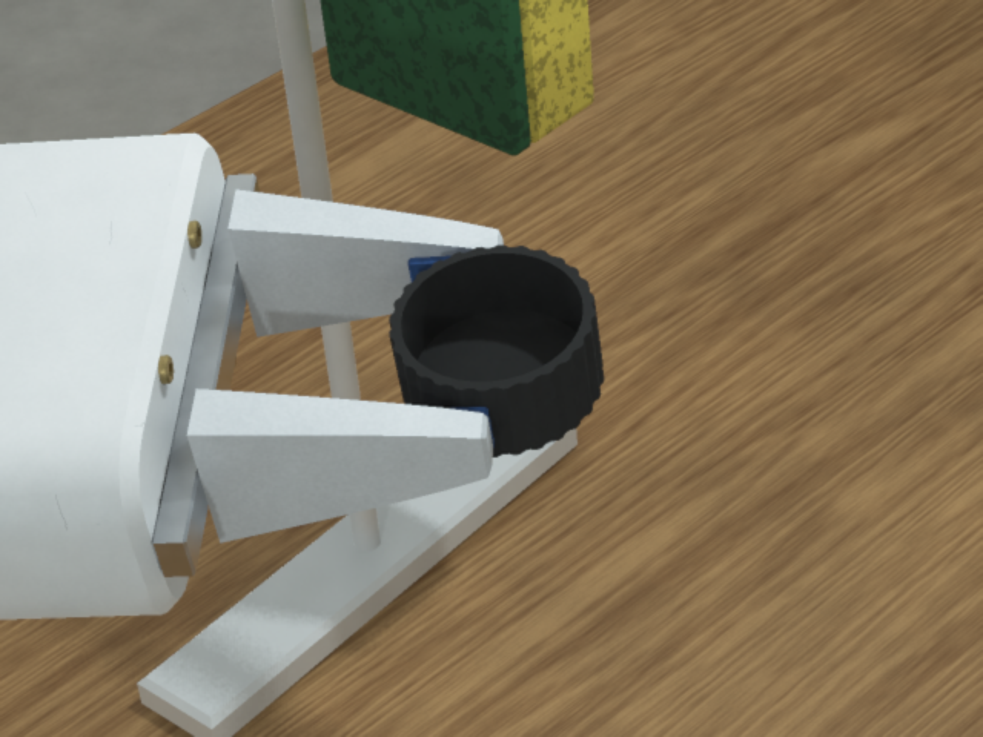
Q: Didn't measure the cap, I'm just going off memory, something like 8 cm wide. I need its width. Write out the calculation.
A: Depth ~ 42.4 cm
Edge pixels: (396, 364), (600, 337)
Apparent size = sqrt((600 - 396)**2 + (364 - 337)**2) = 206 px
Focal length ~ 2450 px
Physical size = depth * apparent size / focal length = 42.4 * 206 / 2450 = 3.6 cm
